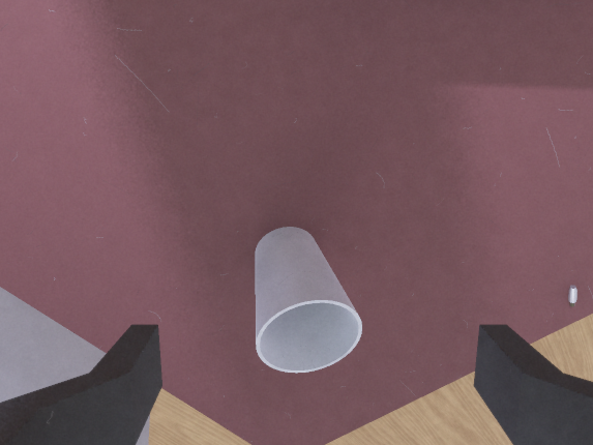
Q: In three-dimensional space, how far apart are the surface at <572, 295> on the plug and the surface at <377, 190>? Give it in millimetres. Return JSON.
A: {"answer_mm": 322}
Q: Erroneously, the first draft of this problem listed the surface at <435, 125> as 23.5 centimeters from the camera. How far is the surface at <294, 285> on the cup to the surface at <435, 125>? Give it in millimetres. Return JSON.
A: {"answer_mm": 185}
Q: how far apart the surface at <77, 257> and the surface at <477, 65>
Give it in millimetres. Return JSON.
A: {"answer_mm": 379}
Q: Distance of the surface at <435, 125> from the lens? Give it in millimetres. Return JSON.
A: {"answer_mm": 408}
